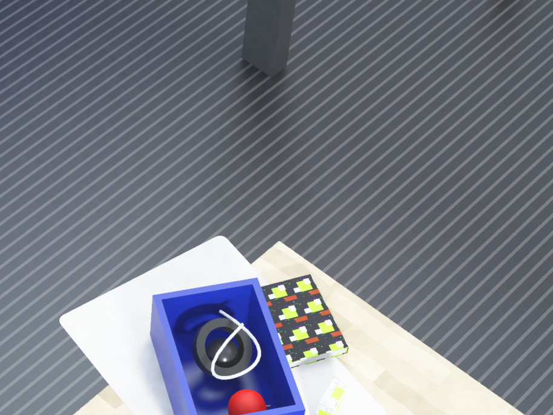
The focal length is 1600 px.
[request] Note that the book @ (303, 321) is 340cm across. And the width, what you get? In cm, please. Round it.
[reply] I think there's been a mix-up: it looks like 11cm, not 340cm.
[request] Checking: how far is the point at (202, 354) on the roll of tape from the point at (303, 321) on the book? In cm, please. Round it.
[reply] It's about 25cm.
